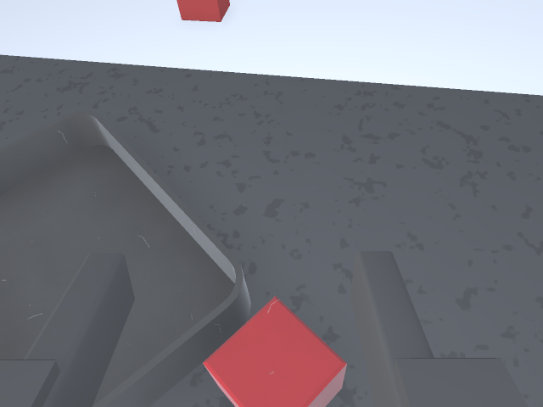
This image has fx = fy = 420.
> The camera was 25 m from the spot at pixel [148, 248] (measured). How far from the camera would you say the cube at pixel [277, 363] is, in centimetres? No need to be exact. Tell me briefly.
Around 17 centimetres.
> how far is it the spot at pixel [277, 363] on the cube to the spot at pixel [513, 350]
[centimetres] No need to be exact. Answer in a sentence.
My estimate is 12 centimetres.
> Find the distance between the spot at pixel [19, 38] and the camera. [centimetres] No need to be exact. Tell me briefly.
Approximately 227 centimetres.
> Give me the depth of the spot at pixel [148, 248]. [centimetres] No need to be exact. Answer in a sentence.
About 25 centimetres, going by the photo. Is 25 m a typo?
